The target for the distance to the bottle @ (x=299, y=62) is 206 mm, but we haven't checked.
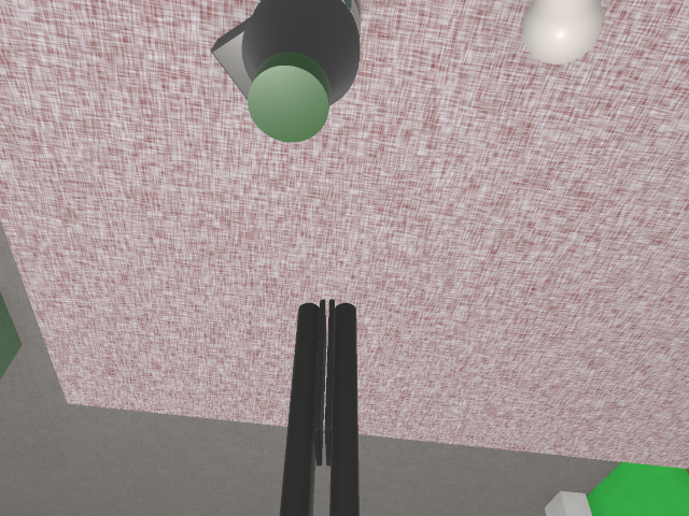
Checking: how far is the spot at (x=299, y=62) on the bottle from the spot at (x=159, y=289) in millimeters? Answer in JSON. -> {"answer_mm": 355}
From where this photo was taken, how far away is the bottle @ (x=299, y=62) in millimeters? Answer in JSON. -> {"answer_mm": 186}
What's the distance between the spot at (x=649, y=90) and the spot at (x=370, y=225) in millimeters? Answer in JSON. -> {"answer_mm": 217}
